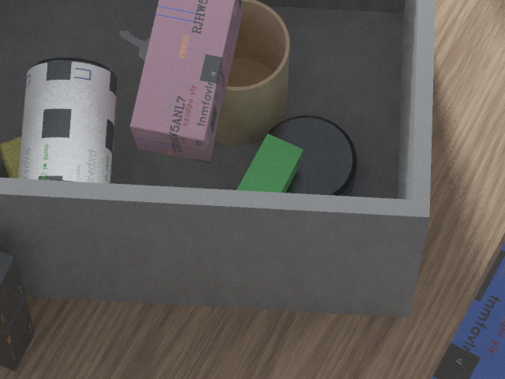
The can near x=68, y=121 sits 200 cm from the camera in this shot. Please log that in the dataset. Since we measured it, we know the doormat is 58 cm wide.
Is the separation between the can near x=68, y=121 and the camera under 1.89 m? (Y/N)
N.
